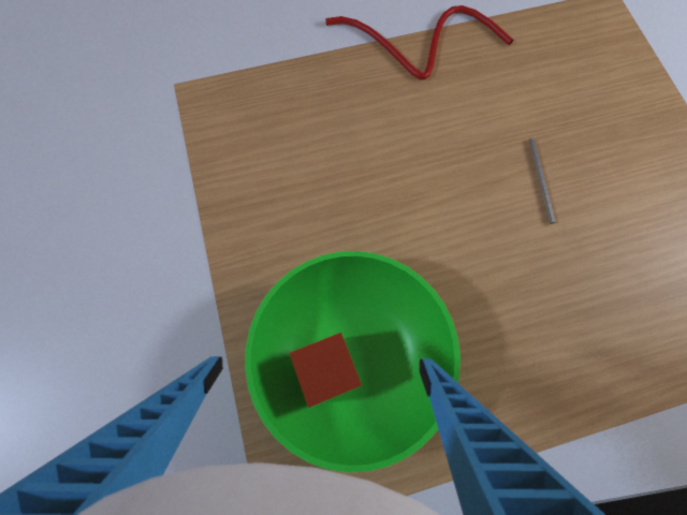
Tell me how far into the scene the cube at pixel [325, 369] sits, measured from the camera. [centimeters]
about 20.2 cm
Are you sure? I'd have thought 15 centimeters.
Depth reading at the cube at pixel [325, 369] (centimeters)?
about 20.2 cm
